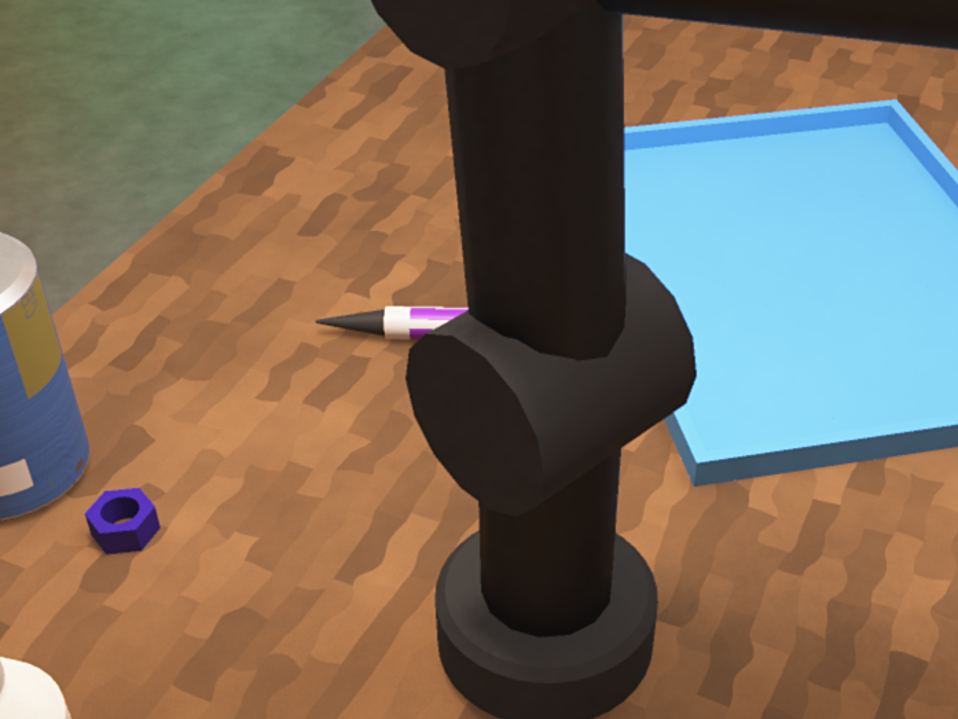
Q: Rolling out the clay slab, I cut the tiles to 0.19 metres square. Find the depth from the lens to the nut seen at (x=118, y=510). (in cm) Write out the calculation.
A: Real span ≈ 2.9 cm
Edge pixels: (88, 526), (157, 516)
Span in the image = √((157 − 88)² + (526 − 516)²) = 70 px
Focal length ≈ 1340 px
Distance = focal length × real span ÷ span in the image = 1340 × 2.9 ÷ 70 = 55.5 cm
